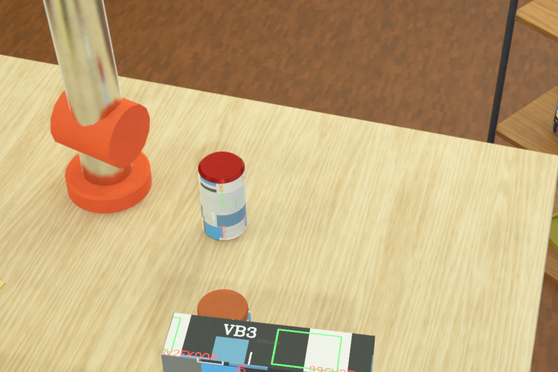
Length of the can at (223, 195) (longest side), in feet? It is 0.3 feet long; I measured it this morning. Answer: 0.3 feet end to end.
